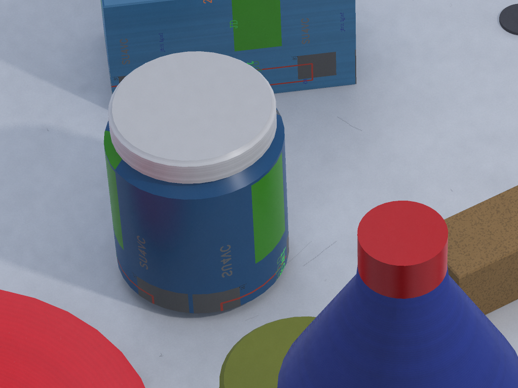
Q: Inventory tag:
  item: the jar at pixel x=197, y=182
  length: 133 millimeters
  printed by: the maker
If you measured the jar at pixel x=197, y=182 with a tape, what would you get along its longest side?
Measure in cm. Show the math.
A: Physical size ~ 13.3 cm (your figure)
So the length is 13.3 cm.
